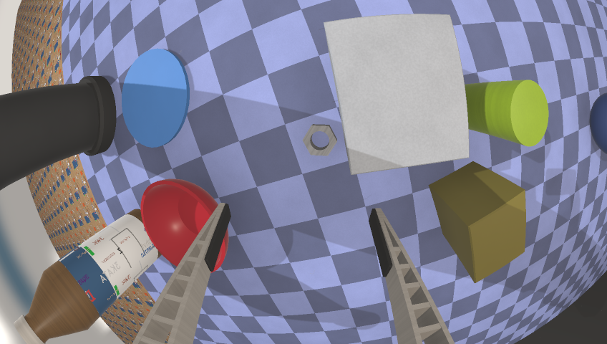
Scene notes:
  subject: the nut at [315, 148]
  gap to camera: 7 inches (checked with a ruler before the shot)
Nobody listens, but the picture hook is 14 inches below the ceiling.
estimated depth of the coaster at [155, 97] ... 8 inches
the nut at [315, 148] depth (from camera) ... 7 inches
